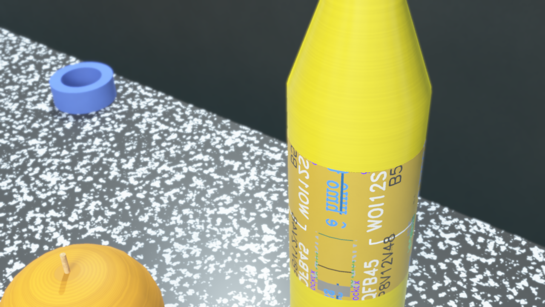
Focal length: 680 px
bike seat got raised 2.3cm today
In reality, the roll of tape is 4.8cm wide.
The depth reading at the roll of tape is 52.5cm.
